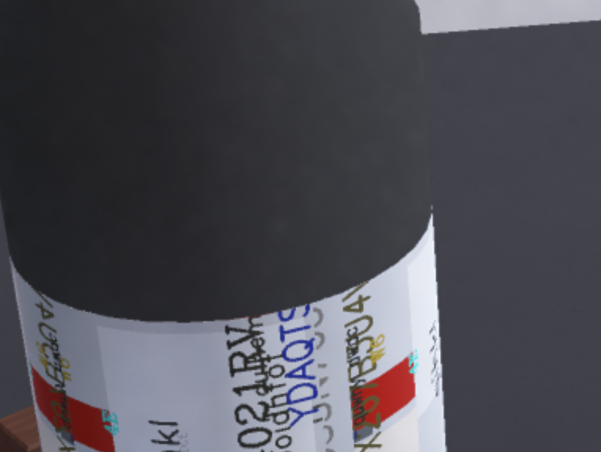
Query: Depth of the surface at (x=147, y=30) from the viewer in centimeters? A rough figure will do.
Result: ~29 centimeters
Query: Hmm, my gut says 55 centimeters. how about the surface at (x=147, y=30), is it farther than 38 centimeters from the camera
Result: nope
